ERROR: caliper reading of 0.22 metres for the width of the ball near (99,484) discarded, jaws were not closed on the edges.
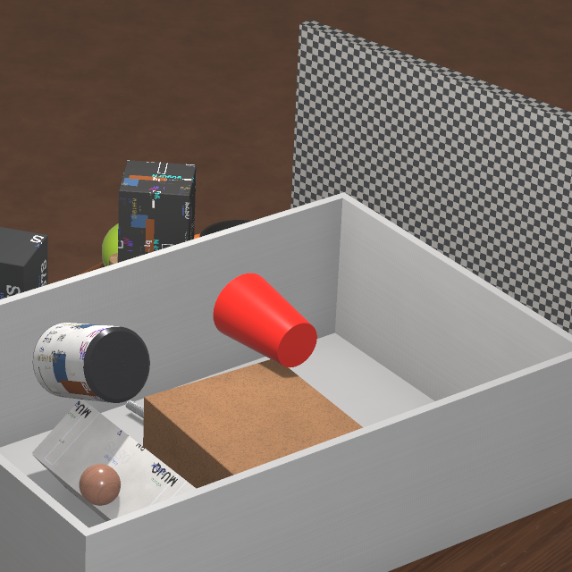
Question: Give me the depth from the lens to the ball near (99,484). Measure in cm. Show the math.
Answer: Actual size ≈ 3.9 cm
Edge pixels: (85, 499), (114, 470)
Size in the image = √((114 - 85)² + (499 - 470)²) = 41 px
Focal length ≈ 2970 px
Depth = focal length · actual size / size in the image = 2970 · 3.9 / 41 = 282.5 cm
